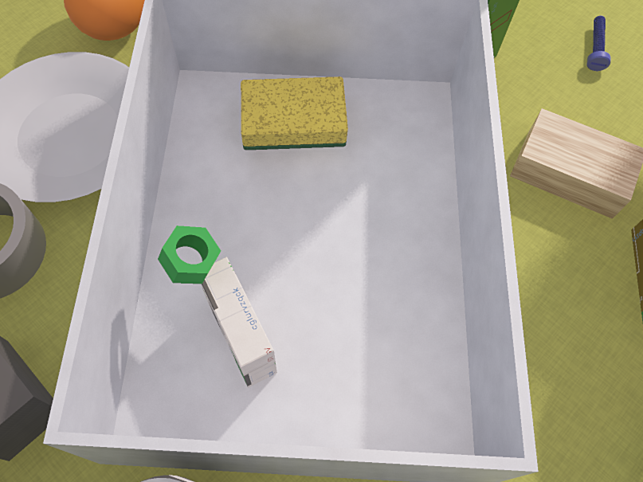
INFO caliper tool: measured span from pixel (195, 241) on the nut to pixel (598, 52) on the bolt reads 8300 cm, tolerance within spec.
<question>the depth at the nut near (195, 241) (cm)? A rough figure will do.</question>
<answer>Approximately 47 cm</answer>
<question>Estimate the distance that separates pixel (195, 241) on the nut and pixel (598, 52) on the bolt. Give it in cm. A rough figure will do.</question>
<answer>It looks closer to 47 cm, so I'd double-check that 8300 cm.</answer>
